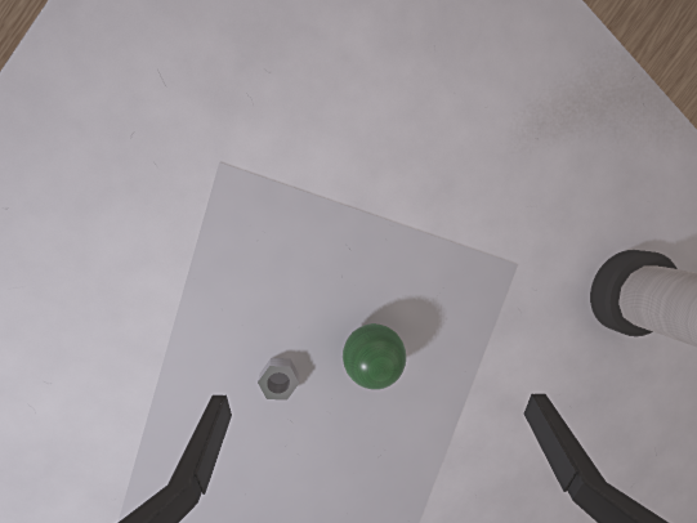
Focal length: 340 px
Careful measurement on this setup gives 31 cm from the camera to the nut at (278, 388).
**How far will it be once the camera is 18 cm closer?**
13 cm

